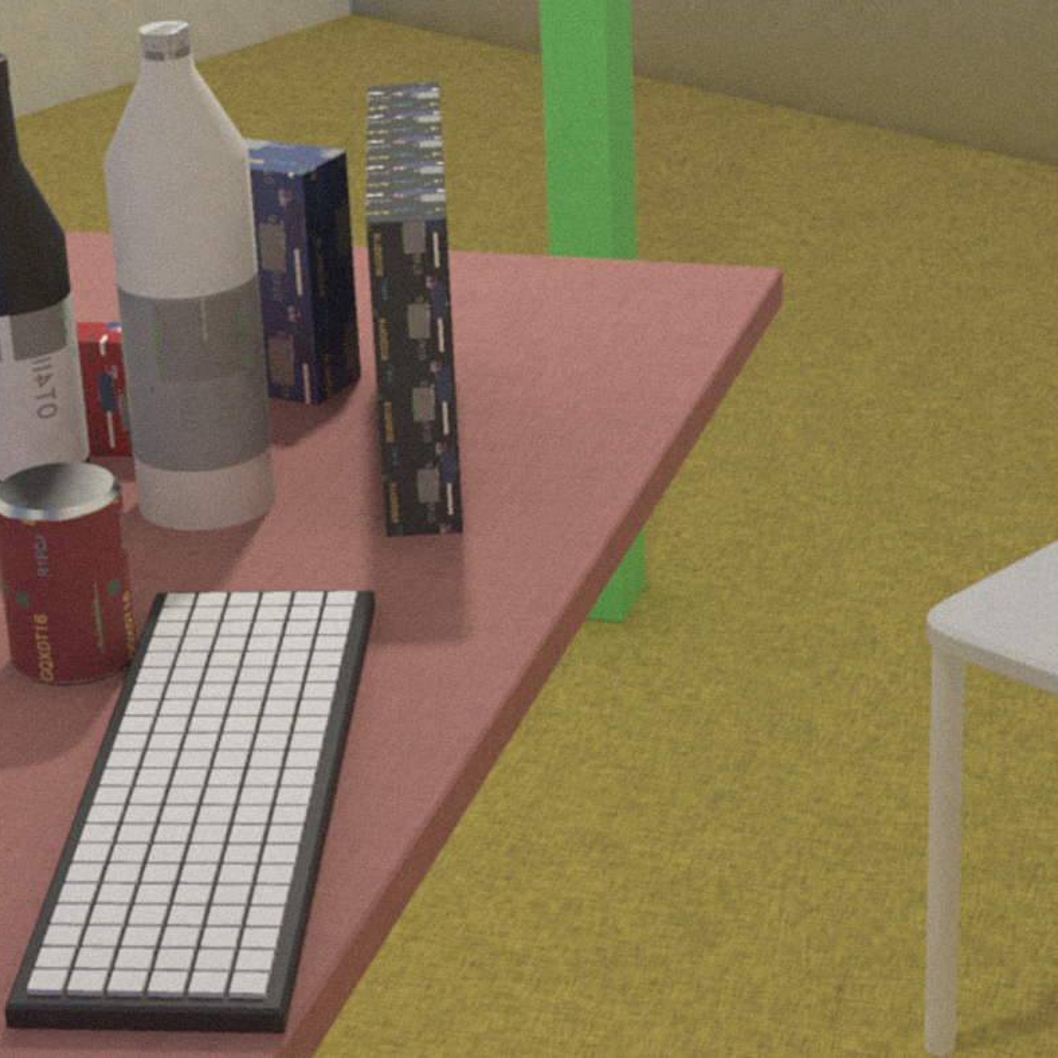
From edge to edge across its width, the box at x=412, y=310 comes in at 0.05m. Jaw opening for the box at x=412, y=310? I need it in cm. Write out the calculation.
True size ~ 5.0 cm (as stated)
No estimate is needed, so the answer is 5.0 cm.
